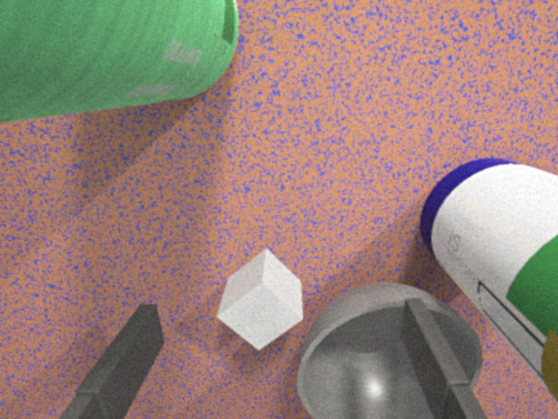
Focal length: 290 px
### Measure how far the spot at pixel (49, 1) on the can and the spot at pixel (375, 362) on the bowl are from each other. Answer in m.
0.22 meters

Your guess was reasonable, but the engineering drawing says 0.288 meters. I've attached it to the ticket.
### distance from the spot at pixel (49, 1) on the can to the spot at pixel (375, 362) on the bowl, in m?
0.288 meters

